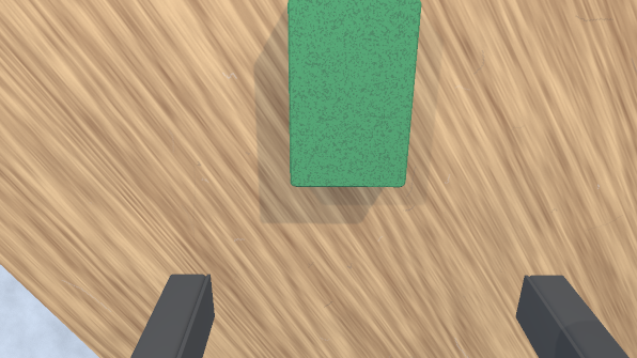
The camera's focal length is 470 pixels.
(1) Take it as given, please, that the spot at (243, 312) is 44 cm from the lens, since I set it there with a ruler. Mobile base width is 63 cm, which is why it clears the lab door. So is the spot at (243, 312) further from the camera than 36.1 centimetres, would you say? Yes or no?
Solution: yes
